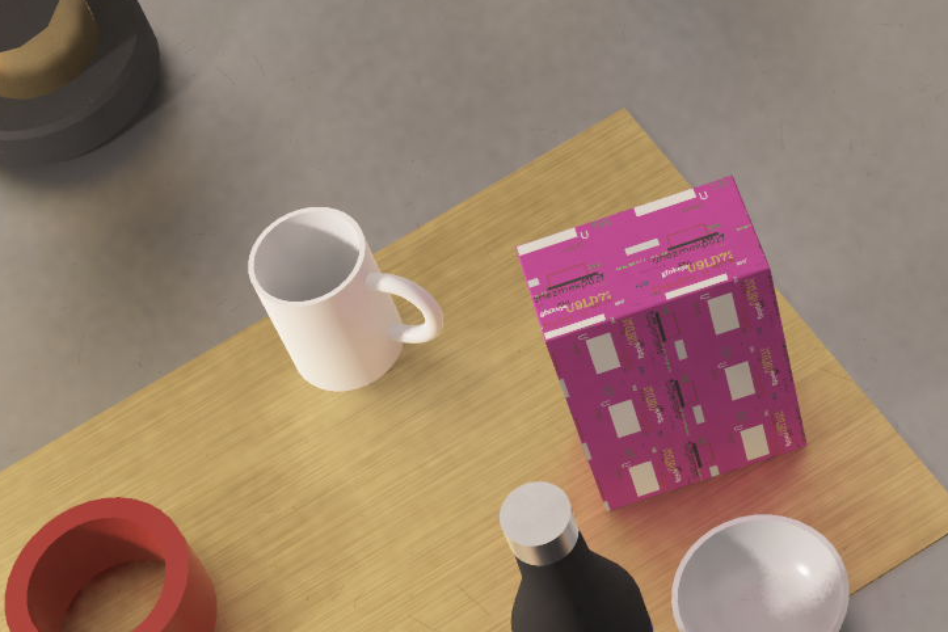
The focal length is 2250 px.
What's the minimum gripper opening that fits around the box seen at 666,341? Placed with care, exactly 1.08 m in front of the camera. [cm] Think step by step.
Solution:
Distance = 108.0 cm (from the question)
Opposite edges: (559, 380), (778, 307)
Size in the image = √((778 - 559)² + (380 - 307)²) = 231 px
Physical size = distance · size in the image / focal length = 108.0 · 231 / 2250 = 11.1 cm
